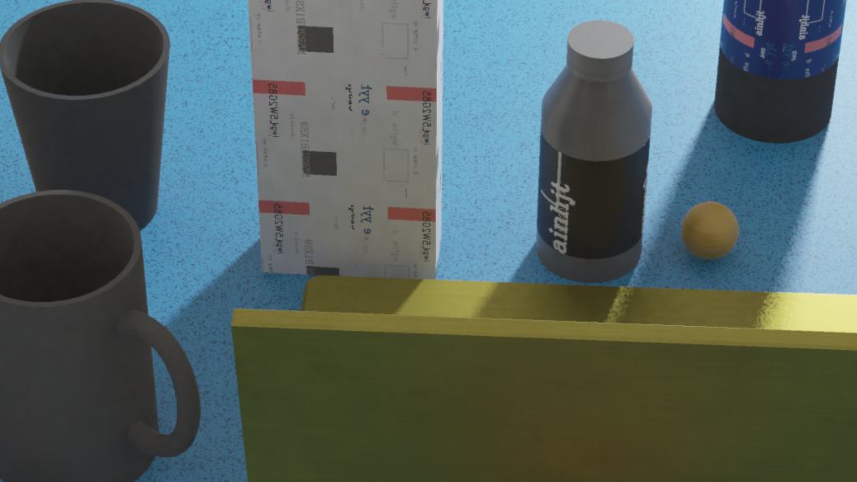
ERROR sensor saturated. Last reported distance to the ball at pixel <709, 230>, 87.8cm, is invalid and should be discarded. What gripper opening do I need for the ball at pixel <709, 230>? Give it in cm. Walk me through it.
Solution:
Depth ≈ 122.5 cm
Edges: (680, 230), (738, 230)
Apparent size = 738 − 680 = 58 px
Focal length ≈ 2580 px
Real size = depth × apparent size / focal length = 122.5 × 58 / 2580 = 2.8 cm
